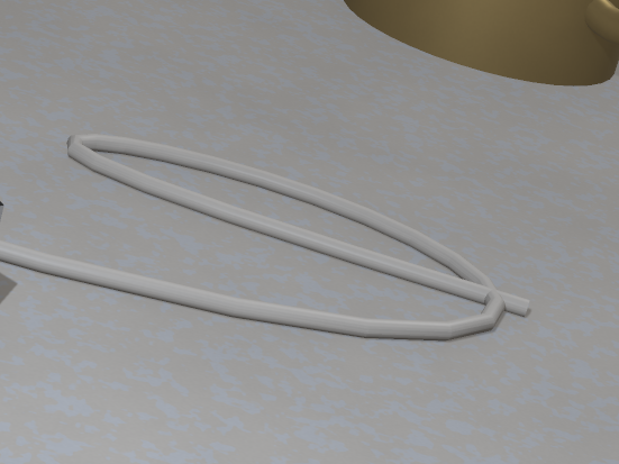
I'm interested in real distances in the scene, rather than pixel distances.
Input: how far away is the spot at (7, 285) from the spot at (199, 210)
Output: 0.074 m.
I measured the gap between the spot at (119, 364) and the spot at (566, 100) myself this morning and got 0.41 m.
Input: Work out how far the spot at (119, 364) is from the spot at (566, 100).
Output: 0.41 m.
